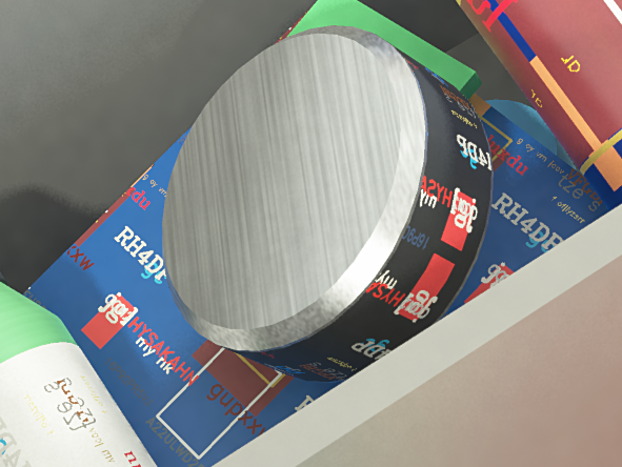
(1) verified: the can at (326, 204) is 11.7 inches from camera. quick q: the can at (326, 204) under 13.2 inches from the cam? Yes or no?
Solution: yes
